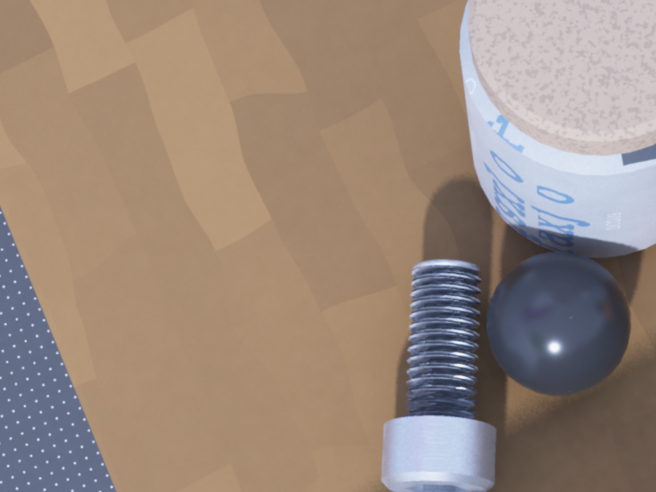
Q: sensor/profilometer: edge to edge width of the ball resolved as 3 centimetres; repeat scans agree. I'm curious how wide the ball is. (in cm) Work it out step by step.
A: Physical span = 3.0 cm (as stated)
So the width is 3.0 cm.
